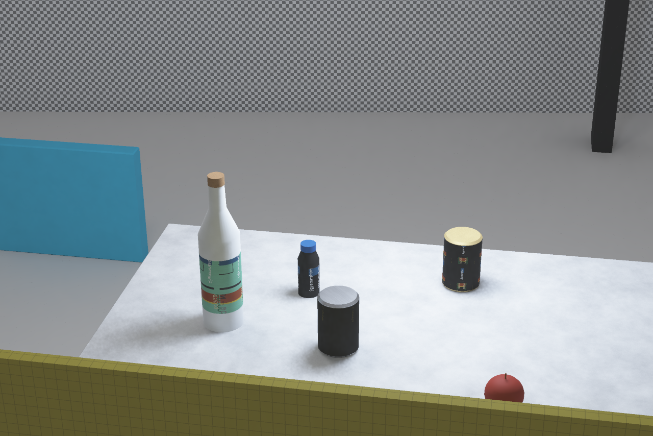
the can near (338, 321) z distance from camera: 1.99 m.
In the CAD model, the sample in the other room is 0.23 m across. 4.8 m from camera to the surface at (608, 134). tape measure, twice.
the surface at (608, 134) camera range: 4.8 m.
